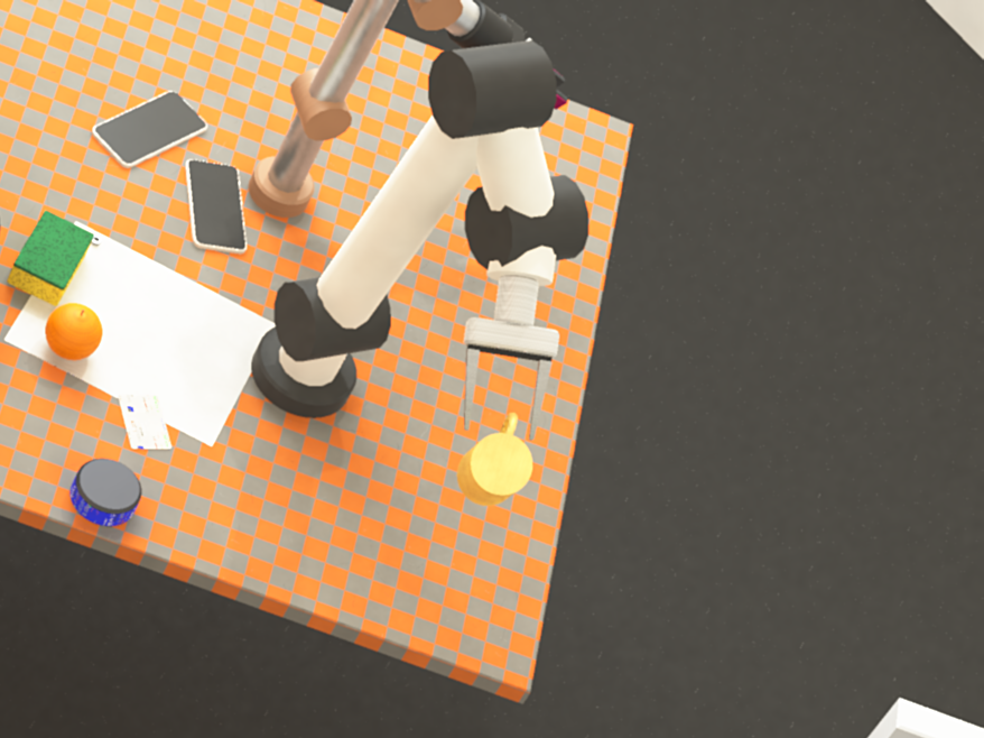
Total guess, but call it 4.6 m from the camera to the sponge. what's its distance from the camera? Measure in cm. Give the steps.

Real span ≈ 7.4 cm
Endpoints: (25, 245), (76, 270)
Span in the image = √((76 - 25)² + (270 - 245)²) = 57 px
Focal length ≈ 3670 px
Distance from the camera = focal length · real span / span in the image = 3670 · 7.4 / 57 = 476.5 cm
